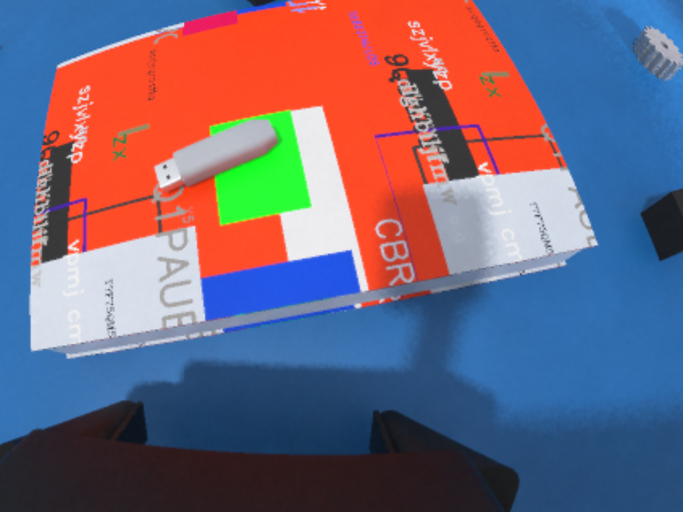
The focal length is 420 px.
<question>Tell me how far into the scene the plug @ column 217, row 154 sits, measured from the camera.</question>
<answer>approximately 136 mm</answer>
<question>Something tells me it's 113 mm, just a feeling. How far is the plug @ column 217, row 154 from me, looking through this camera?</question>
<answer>approximately 136 mm</answer>
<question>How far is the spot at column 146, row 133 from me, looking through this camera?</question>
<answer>approximately 150 mm</answer>
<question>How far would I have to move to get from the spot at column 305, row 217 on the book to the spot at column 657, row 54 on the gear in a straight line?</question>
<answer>approximately 271 mm</answer>
